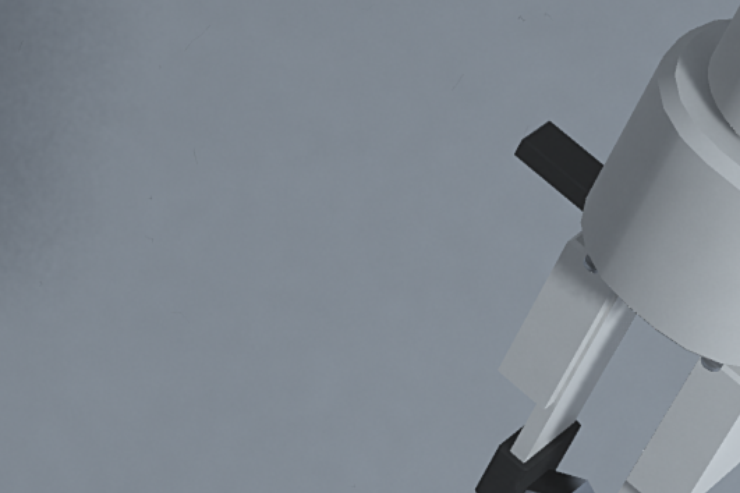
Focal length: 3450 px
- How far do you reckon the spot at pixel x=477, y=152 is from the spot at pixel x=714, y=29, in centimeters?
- 44.7 centimetres.
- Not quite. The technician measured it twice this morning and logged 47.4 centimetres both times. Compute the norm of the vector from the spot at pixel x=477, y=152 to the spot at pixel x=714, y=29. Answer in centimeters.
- 47.4 centimetres.
